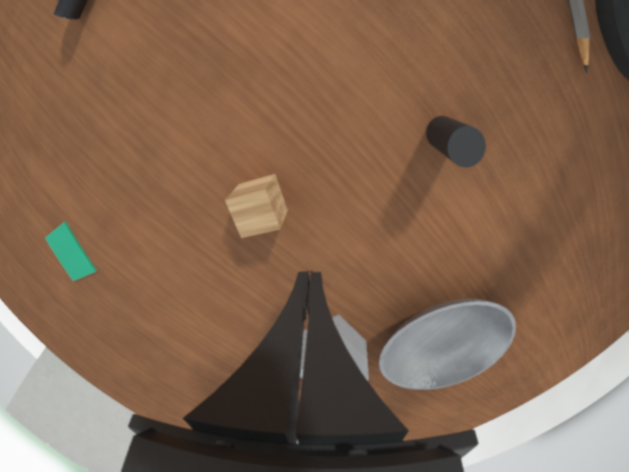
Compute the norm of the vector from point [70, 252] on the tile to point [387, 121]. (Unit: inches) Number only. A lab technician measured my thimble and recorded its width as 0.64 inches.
11.3
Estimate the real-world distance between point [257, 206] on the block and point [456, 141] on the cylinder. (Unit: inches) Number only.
3.9
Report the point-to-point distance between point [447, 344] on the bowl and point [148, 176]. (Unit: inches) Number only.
10.3
